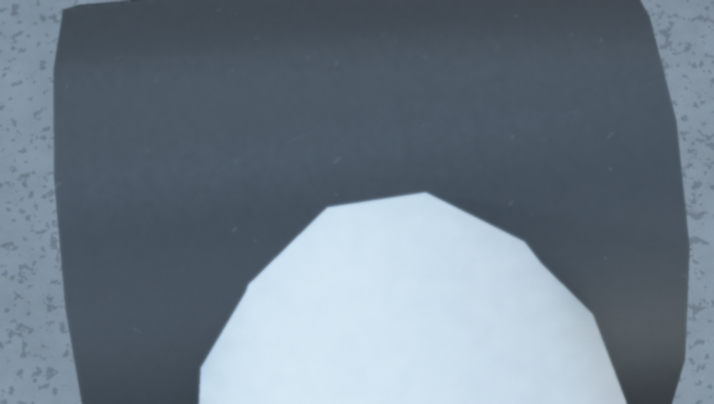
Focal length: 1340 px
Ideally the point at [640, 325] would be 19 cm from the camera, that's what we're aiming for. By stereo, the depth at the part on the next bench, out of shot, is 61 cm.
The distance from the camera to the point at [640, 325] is 26 cm.
